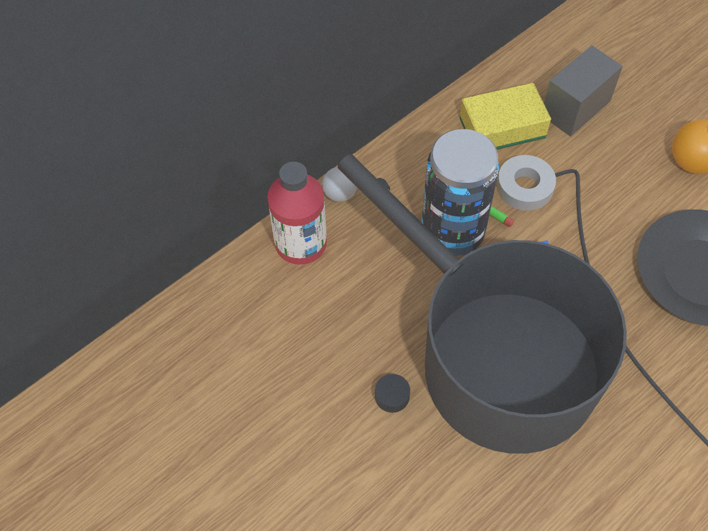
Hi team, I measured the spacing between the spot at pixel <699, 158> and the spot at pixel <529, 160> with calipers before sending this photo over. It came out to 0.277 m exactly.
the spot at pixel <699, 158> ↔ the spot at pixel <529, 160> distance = 0.277 m
